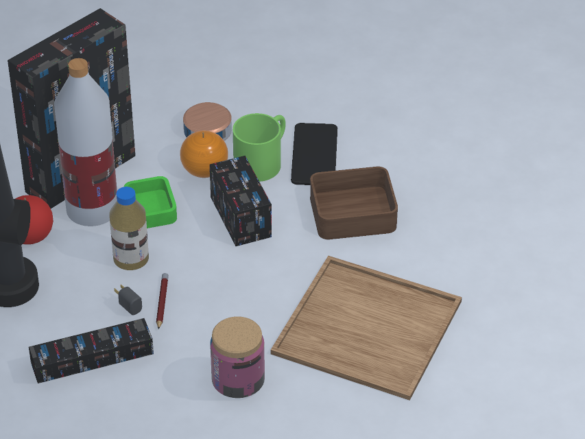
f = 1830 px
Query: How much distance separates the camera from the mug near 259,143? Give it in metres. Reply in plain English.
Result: 3.18m or so.
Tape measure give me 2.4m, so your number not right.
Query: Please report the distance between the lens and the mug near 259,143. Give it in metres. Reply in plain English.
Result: The depth is 2.4m.
